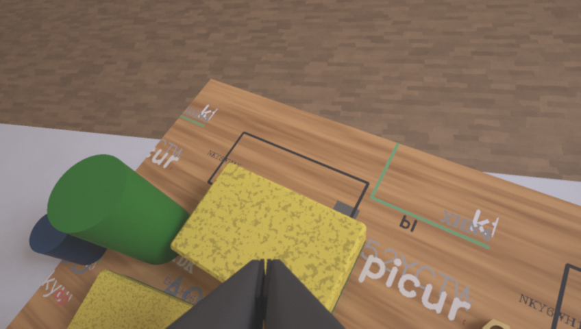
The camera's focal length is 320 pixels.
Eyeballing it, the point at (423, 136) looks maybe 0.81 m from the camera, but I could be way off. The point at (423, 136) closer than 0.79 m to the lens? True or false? false
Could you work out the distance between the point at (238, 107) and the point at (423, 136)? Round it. 0.95 m
